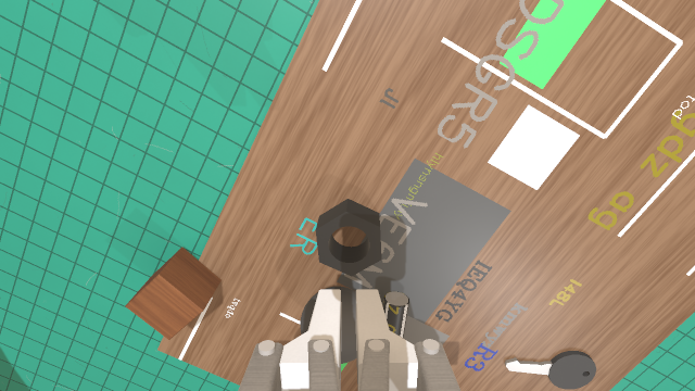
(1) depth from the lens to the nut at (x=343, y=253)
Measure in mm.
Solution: approx. 219 millimetres
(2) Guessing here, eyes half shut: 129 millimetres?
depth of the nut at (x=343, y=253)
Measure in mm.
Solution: approx. 219 millimetres
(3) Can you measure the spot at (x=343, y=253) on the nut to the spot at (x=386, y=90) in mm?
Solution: approx. 86 millimetres
